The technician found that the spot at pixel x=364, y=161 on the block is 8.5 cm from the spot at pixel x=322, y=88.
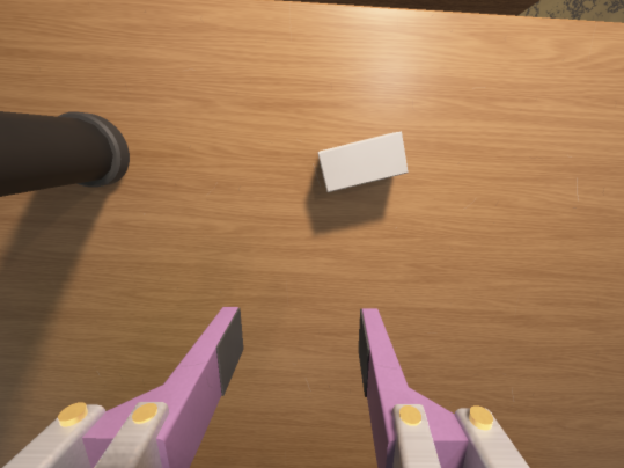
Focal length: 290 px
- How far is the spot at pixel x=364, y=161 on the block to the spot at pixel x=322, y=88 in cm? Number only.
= 8.5
